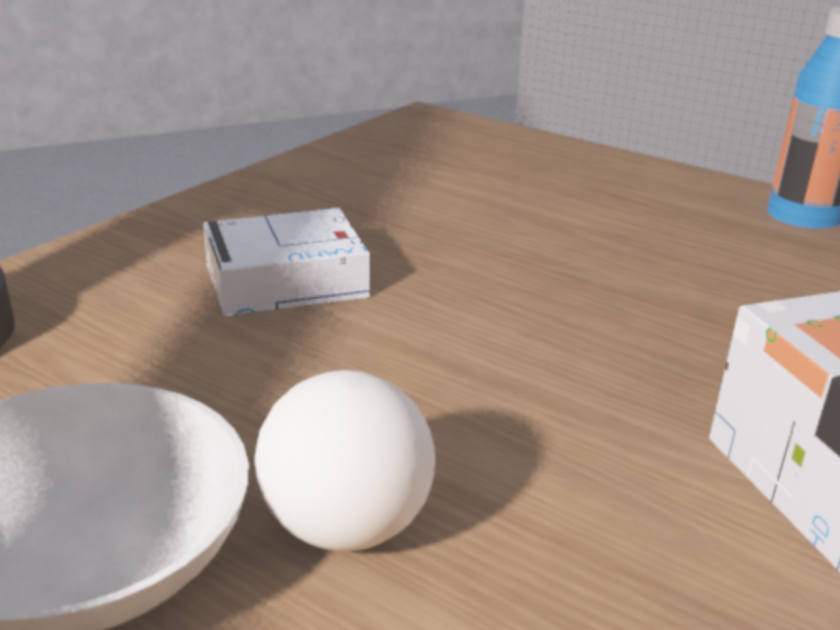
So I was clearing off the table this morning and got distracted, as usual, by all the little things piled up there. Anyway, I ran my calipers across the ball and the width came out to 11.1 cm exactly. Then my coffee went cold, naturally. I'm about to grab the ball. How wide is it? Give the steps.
True size = 11.1 cm (given)
Answer: 11.1 cm
